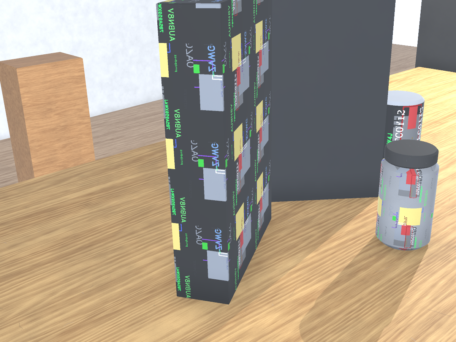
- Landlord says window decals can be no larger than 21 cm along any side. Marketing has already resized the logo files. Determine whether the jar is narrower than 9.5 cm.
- Yes.
